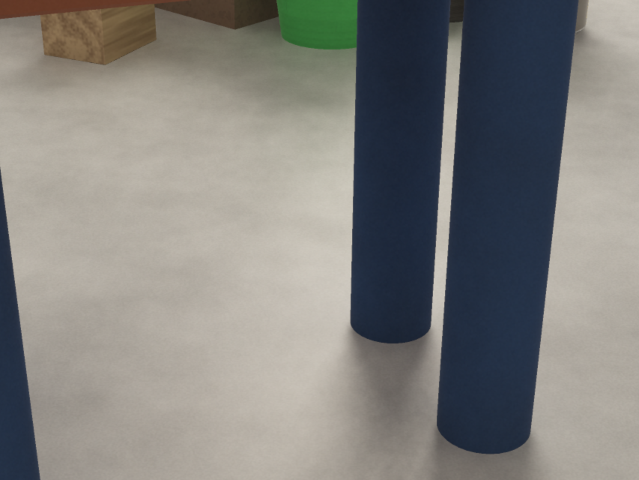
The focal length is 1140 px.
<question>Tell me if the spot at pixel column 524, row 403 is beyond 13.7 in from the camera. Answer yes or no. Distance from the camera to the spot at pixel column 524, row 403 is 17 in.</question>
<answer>Yes.</answer>
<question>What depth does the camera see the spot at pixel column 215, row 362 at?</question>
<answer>Roughly 19.4 in.</answer>
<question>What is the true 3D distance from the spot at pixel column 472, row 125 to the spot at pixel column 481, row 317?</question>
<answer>Roughly 2.8 in.</answer>
